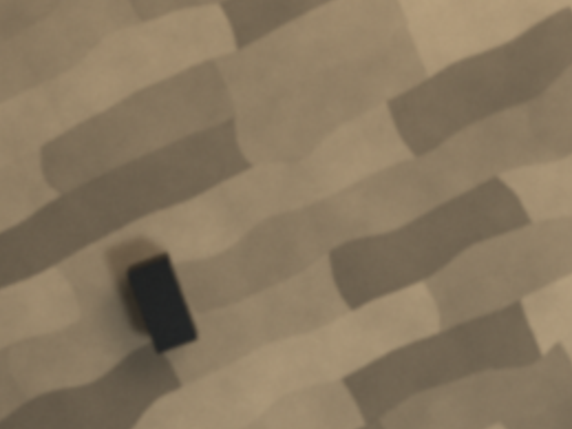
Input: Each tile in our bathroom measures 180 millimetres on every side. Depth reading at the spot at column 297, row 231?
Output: The spot at column 297, row 231 is at a depth of 421 millimetres.
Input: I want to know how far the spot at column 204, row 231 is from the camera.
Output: The scene depth at the spot at column 204, row 231 is 413 millimetres.
